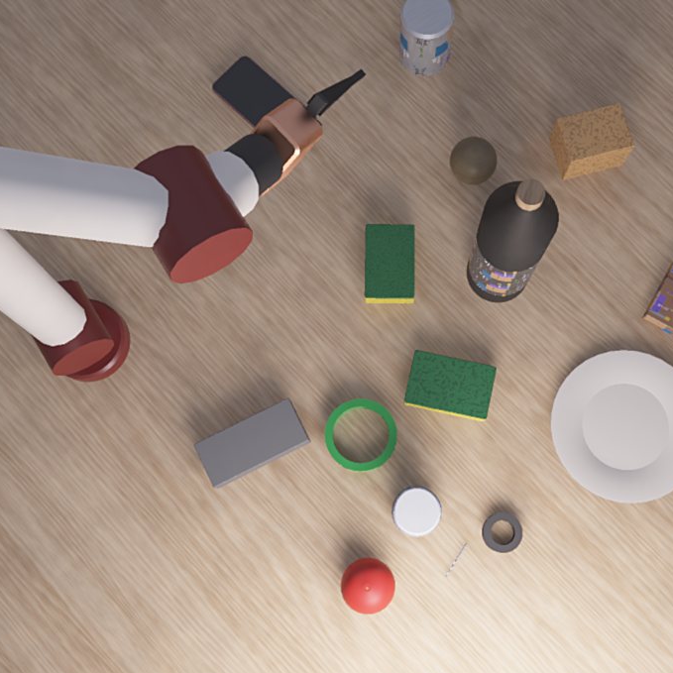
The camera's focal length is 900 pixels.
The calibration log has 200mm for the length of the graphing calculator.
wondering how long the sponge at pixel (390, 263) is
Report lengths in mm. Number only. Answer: 111
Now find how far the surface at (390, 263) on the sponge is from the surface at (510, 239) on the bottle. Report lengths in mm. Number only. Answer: 258
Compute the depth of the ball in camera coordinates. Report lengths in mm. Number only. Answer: 1226
